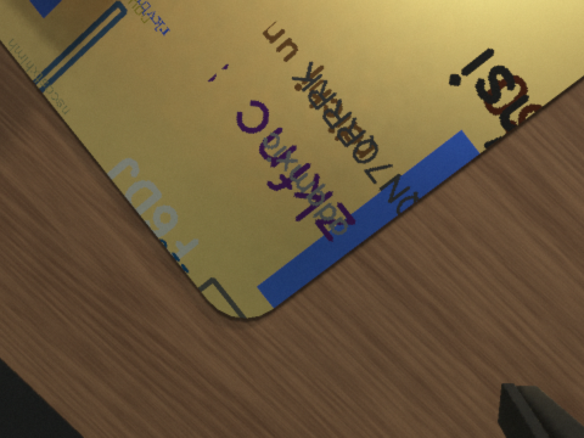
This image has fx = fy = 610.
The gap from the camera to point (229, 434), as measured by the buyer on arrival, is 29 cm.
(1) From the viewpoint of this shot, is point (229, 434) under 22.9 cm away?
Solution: No
